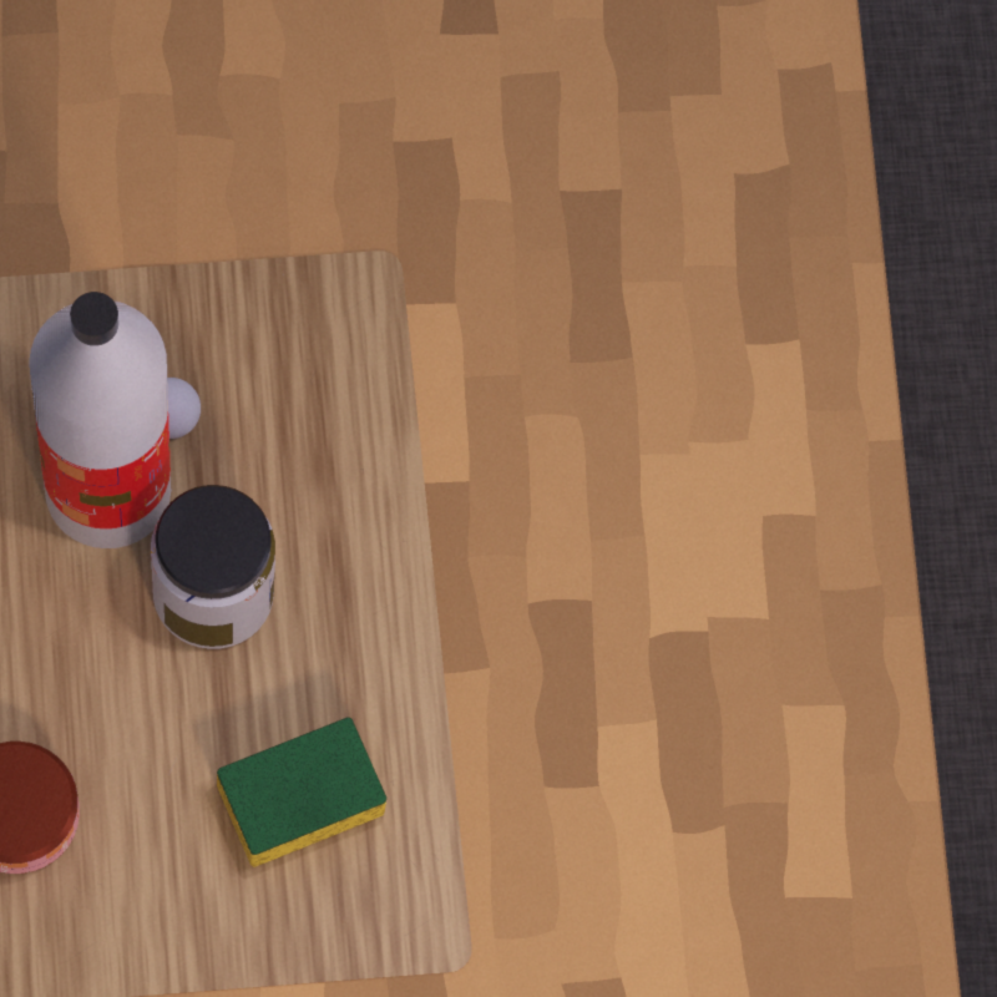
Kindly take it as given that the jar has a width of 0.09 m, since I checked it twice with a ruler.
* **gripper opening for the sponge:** 0.08 m
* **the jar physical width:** 0.09 m
